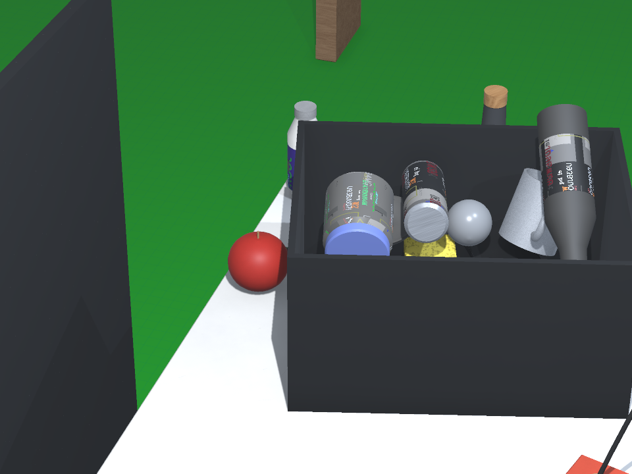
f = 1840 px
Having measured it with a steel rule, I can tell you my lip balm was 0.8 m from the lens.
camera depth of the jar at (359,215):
2.2 m
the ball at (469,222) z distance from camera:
2.2 m
